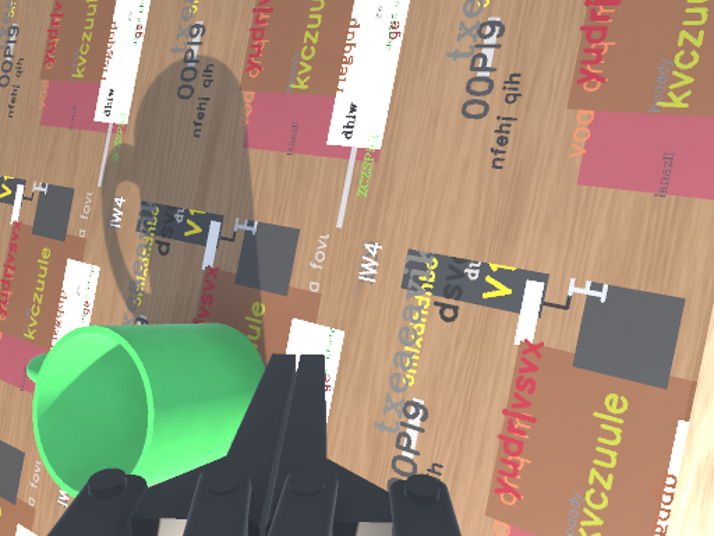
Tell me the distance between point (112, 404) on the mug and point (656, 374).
Straight line: 249 mm.
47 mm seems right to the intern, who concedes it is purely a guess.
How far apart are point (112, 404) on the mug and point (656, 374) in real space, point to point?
It comes to 249 mm.
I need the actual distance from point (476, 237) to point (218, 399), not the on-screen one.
That's roughly 136 mm.
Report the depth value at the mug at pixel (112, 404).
293 mm from the camera.
